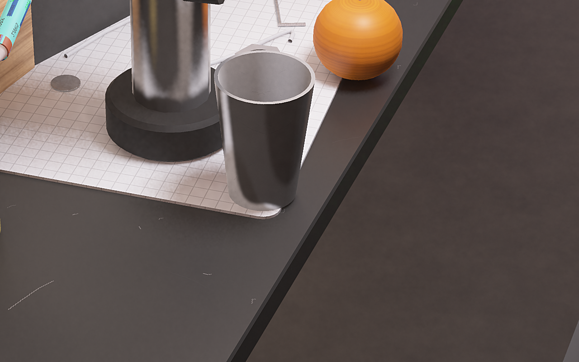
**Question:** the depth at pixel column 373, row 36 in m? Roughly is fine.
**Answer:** Around 1.5m.

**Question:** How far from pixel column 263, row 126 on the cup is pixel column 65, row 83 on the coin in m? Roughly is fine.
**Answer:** Around 0.3m.

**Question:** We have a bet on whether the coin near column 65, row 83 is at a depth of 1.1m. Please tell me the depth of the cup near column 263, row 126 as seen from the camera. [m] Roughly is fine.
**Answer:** Around 1.4m.

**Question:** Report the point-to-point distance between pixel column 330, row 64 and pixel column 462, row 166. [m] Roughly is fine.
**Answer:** Around 1.4m.

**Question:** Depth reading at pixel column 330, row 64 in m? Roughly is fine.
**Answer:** Around 1.6m.

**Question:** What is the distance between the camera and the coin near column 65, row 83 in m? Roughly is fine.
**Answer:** Around 1.6m.

